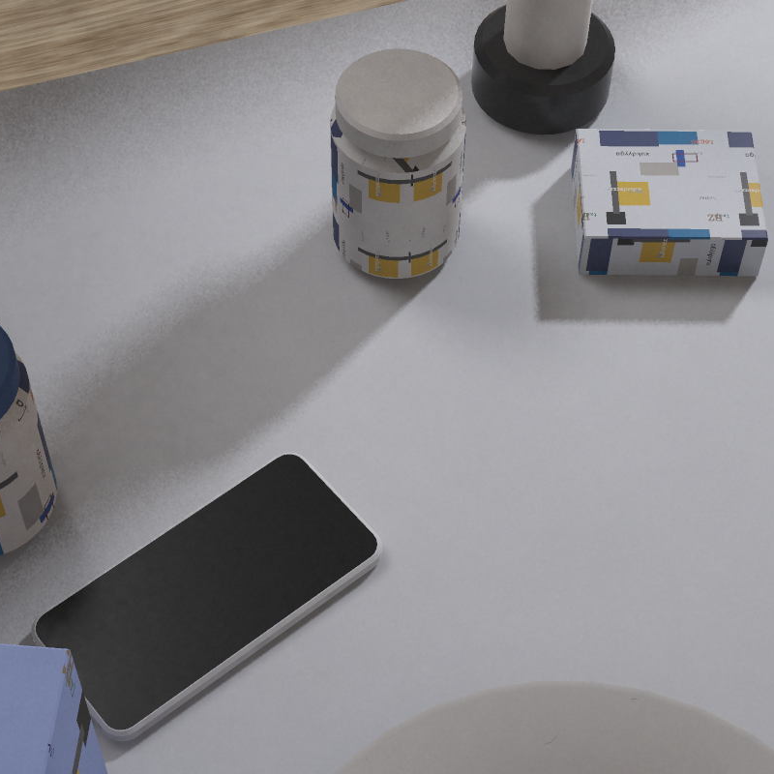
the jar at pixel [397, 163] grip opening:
5.9 centimeters
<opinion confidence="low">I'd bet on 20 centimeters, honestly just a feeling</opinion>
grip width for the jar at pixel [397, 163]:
5.9 centimeters
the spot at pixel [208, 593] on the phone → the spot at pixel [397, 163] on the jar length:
20.6 centimeters
